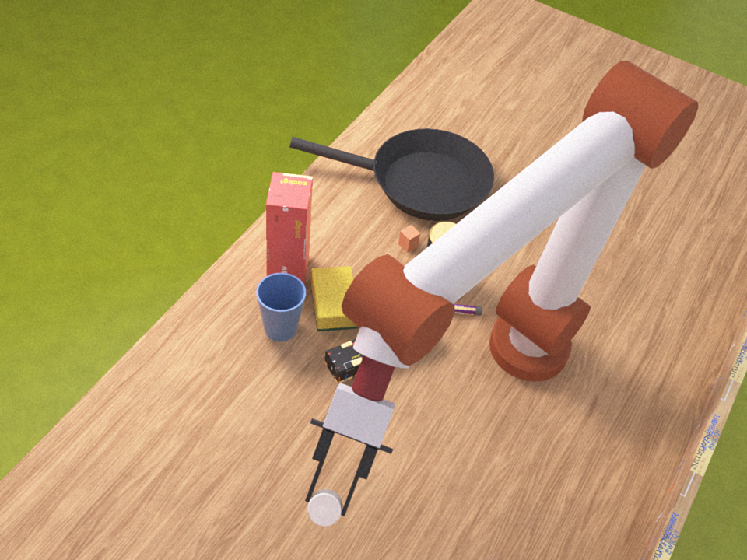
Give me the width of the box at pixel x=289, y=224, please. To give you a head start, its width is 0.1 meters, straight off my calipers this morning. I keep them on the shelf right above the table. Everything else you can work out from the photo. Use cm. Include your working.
True span ≈ 10.0 cm (your figure)
No estimate is needed, so the answer is 10.0 cm.
